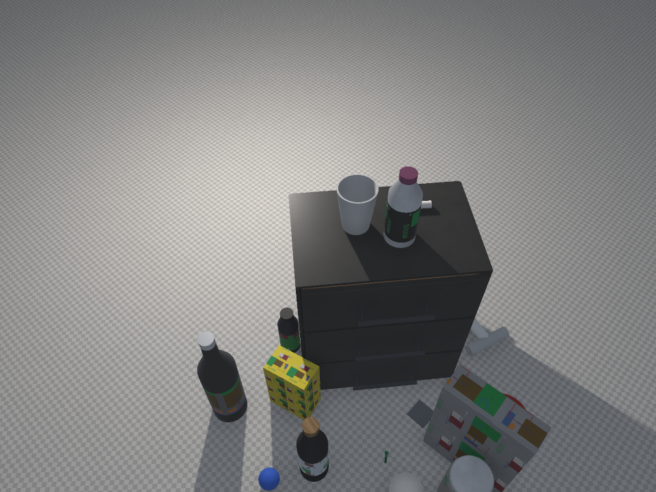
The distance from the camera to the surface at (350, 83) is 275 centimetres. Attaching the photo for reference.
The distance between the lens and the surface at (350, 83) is 275 centimetres.
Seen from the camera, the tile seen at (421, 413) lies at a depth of 166 centimetres.
